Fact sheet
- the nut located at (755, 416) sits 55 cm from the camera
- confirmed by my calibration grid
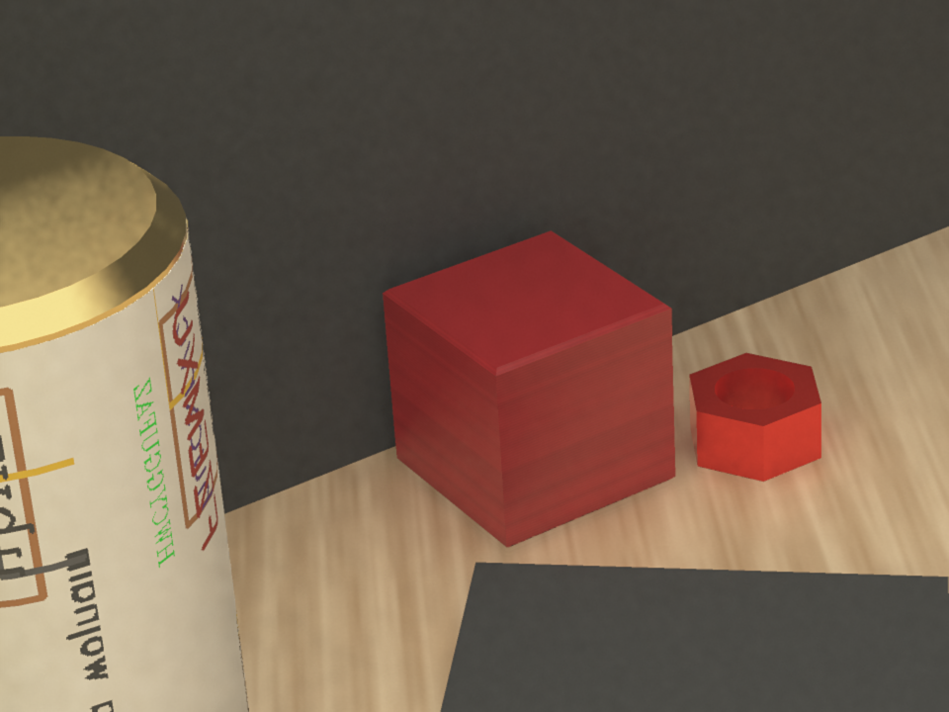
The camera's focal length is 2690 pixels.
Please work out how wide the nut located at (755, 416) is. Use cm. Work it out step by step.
Depth ≈ 55.0 cm, as given
Edges: (690, 417), (820, 417)
Span in the image = 820 − 690 = 130 px
Physical span = depth × span in the image ÷ focal length = 55.0 × 130 ÷ 2690 = 2.7 cm
